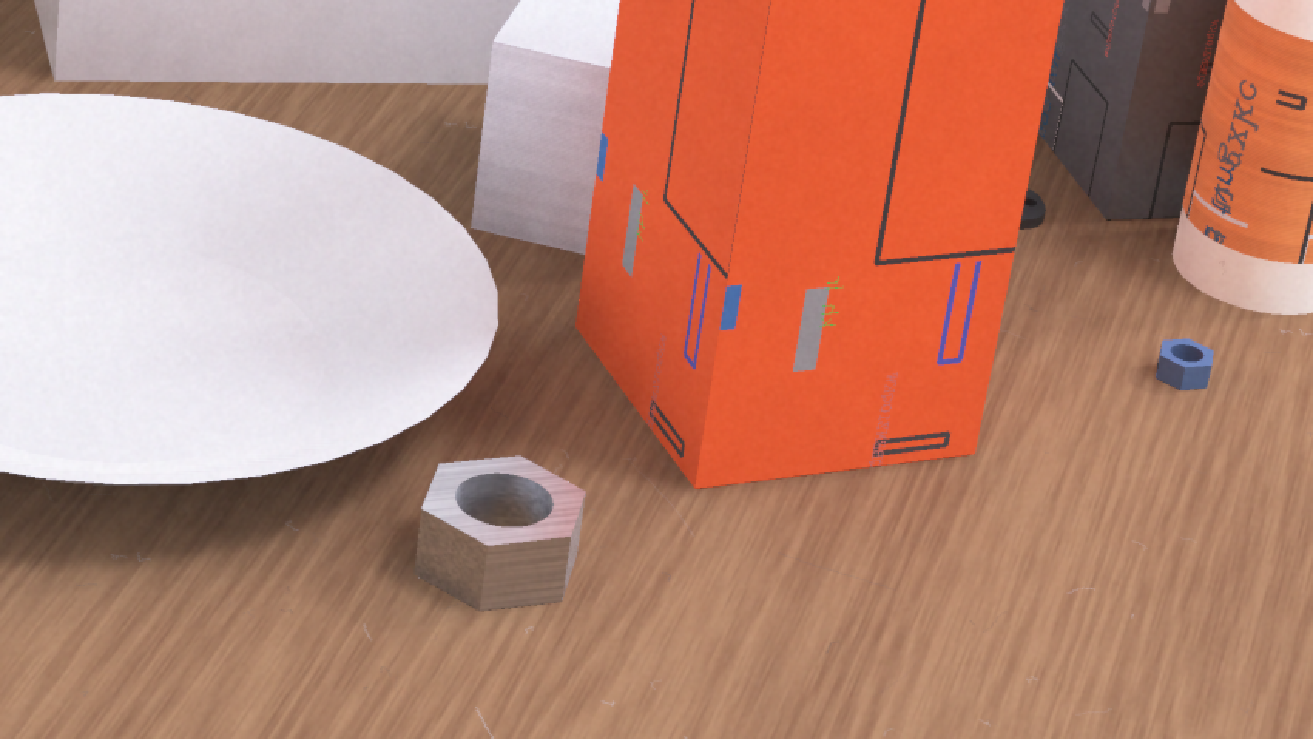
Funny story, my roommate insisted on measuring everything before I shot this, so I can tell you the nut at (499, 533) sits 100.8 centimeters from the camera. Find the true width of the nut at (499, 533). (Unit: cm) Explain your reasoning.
Depth = 100.8 cm (as stated)
Endpoints: (419, 522), (577, 544)
Span in pixels = √((577 − 419)² + (544 − 522)²) = 160 px
Focal length ≈ 3990 px
Actual span = depth × span in pixels / focal length = 100.8 × 160 / 3990 = 4.0 cm
